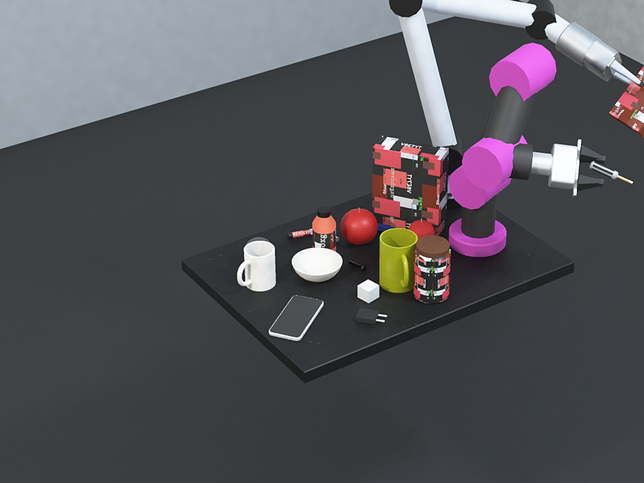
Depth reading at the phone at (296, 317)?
321cm
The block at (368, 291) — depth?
325cm
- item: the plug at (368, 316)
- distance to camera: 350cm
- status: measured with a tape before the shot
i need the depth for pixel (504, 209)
540cm
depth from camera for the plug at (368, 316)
350cm
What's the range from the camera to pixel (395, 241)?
363cm
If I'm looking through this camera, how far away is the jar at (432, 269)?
351cm
